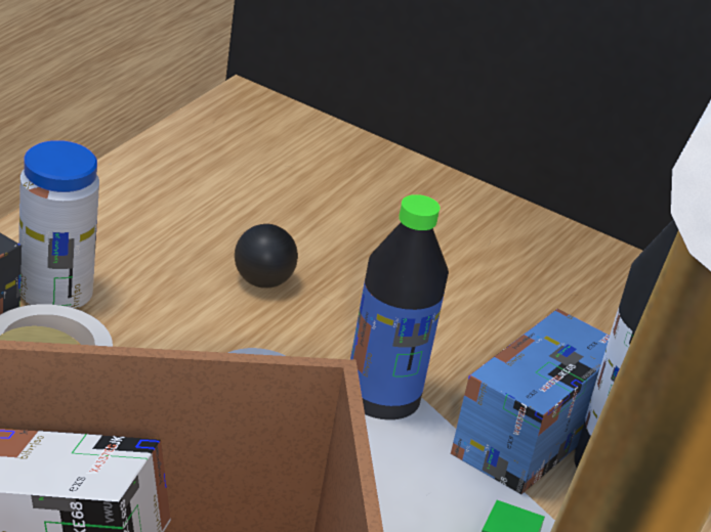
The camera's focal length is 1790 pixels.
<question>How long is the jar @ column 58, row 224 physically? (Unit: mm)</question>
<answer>136 mm</answer>
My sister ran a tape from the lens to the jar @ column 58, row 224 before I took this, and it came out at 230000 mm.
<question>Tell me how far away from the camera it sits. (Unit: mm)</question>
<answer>Roughly 1469 mm. The 230000 mm figure must have the wrong number or unit.</answer>
